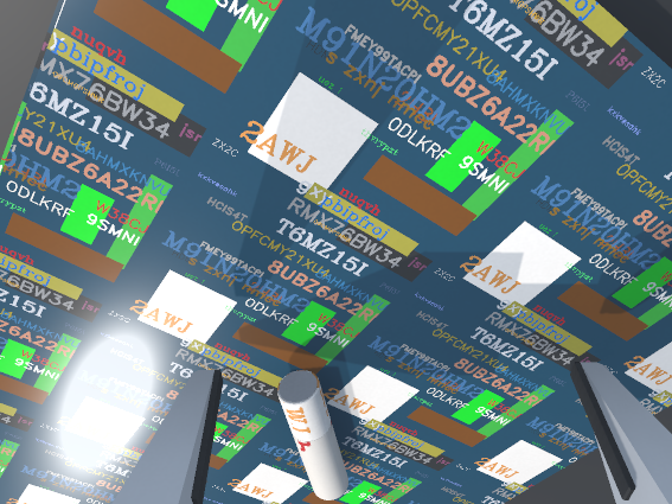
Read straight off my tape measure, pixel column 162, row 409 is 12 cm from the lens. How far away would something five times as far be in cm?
60 centimetres

